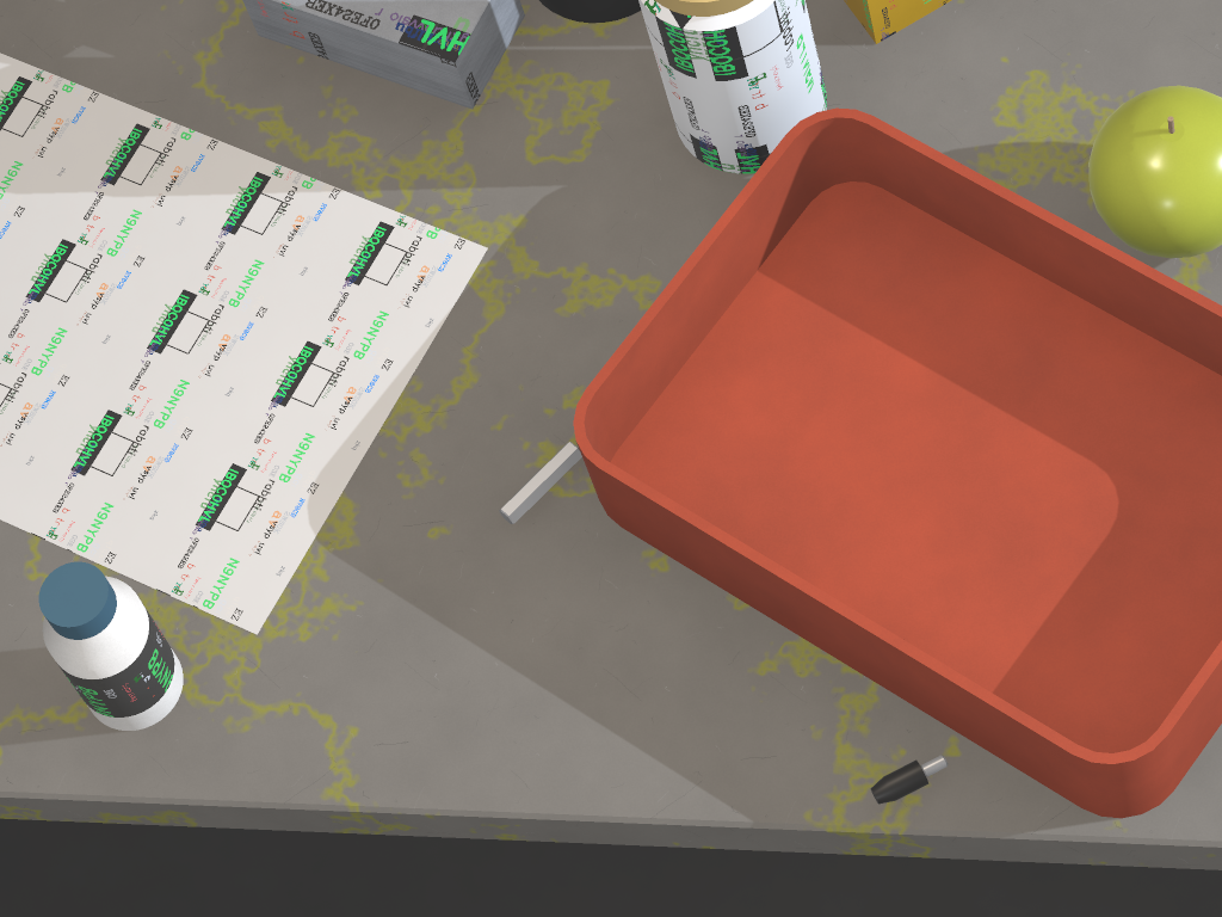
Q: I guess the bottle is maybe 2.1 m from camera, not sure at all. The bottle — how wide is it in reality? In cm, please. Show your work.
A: Depth ≈ 173.8 cm
Endpoints: (65, 673), (150, 616)
Span in pixels = √((150 − 65)² + (673 − 616)²) = 102 px
Focal length ≈ 4120 px
Real span = depth × span in pixels ÷ focal length = 173.8 × 102 ÷ 4120 = 4.3 cm
